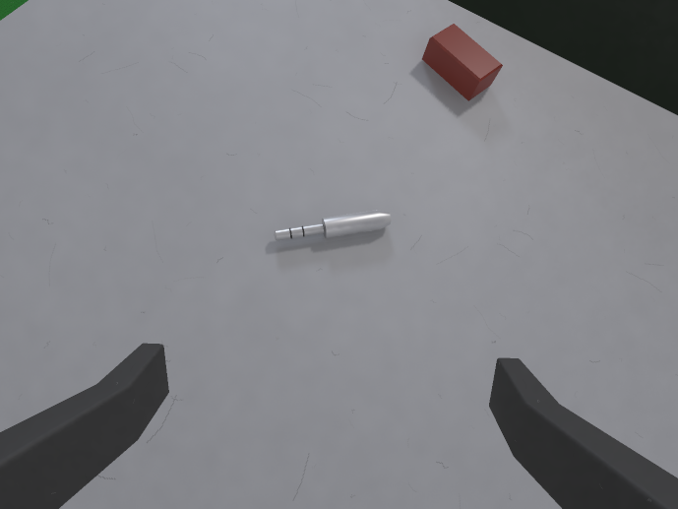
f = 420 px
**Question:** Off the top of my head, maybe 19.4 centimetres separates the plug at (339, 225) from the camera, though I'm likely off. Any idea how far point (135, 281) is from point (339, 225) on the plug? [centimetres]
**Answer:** 12

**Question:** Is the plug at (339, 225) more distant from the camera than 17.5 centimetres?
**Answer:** yes

